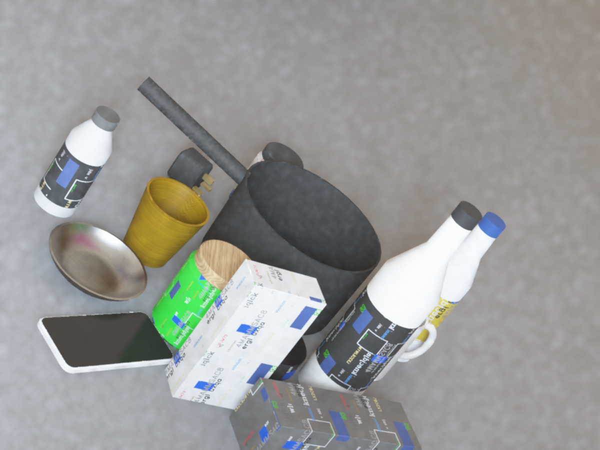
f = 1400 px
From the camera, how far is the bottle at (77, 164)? Looks like 1.6 m.
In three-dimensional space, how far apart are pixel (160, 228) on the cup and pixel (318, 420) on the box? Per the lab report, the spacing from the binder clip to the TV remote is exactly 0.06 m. roughly 0.3 m
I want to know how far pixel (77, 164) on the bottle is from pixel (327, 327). Estimated: 0.4 m.
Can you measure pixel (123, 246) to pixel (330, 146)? 0.63 m or so.
